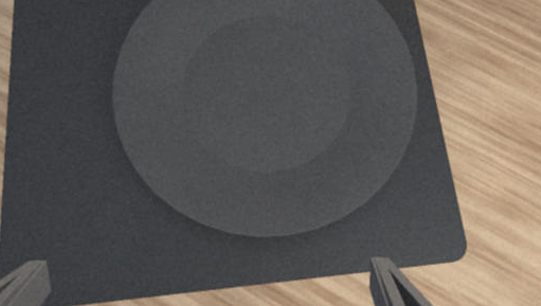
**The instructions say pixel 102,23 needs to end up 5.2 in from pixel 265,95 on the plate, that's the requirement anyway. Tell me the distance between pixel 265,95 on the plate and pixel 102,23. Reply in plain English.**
Somewhere around 6.1 in.

